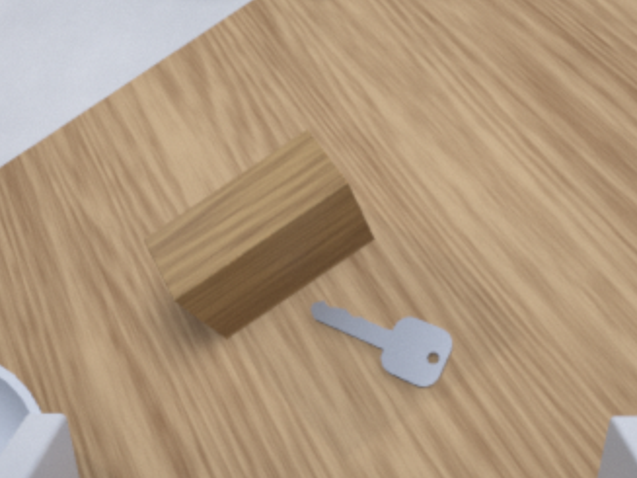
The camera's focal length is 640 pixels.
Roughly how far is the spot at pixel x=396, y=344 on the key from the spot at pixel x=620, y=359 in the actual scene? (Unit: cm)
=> approx. 6.7 centimeters
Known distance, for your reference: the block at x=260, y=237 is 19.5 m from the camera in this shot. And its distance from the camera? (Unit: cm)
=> Roughly 19.5 centimeters. The 19.5 m figure must have the wrong number or unit.
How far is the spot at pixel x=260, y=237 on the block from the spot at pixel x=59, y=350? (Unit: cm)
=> approx. 10.7 centimeters
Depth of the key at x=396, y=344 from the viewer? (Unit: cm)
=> approx. 20.6 centimeters
